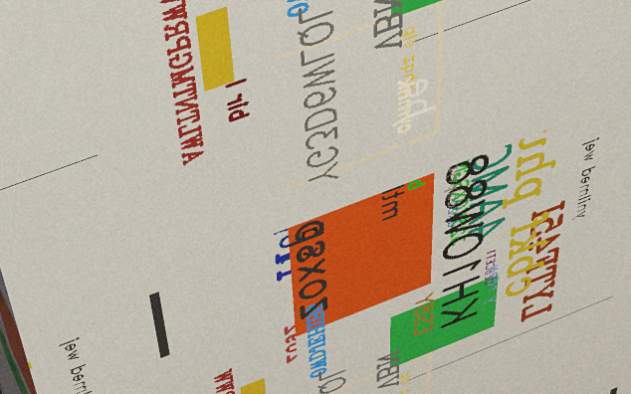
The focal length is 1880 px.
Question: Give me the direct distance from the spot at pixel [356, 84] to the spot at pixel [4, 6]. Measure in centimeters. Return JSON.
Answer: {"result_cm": 5.2}

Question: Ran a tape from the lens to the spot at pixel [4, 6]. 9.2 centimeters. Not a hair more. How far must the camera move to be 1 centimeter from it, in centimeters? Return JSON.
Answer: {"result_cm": 8.2}

